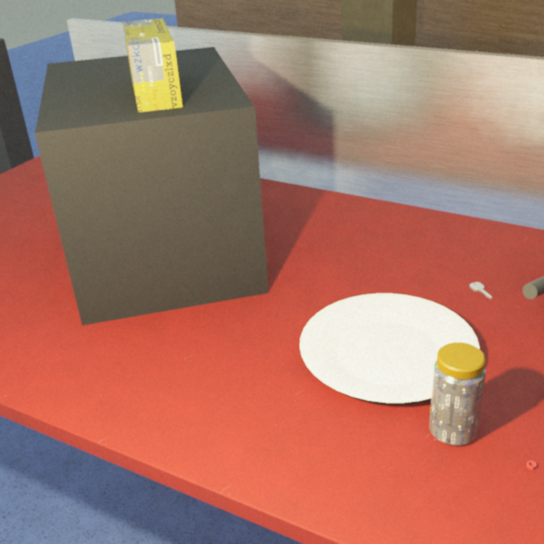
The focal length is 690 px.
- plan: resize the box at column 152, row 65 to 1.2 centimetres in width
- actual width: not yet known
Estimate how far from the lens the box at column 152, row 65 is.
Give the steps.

True size ≈ 6.5 cm
Endpoints: (130, 68), (176, 61)
Size in the image = √((176 − 130)² + (68 − 61)²) = 47 px
Depth = focal length × true size ÷ size in the image = 690 × 6.5 ÷ 47 = 95.4 cm
